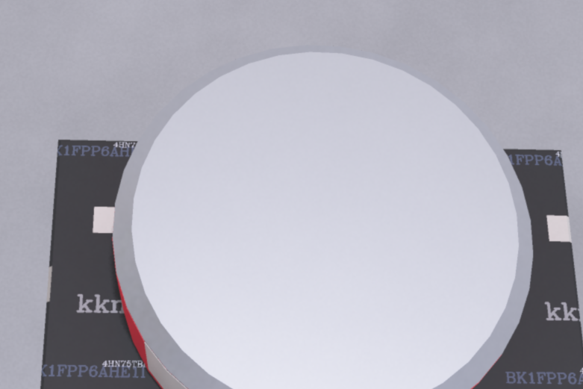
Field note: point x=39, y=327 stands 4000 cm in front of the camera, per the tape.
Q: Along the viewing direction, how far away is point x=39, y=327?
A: It looks closer to 27.6 cm, so I'd double-check that 4000 cm.
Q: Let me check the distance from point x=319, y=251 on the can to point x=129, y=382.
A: 5.5 cm
